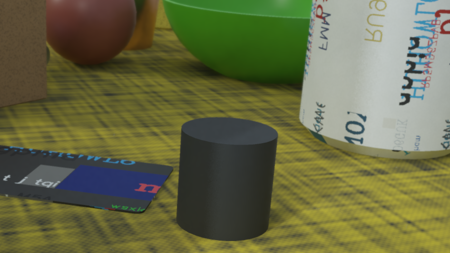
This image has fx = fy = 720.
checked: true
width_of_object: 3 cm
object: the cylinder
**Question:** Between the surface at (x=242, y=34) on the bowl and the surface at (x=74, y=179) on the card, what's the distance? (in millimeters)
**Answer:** 175

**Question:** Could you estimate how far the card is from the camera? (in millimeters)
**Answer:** 272

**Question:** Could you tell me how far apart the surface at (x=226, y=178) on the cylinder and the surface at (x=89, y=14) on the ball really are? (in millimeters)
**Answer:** 246

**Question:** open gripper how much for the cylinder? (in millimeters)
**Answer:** 30

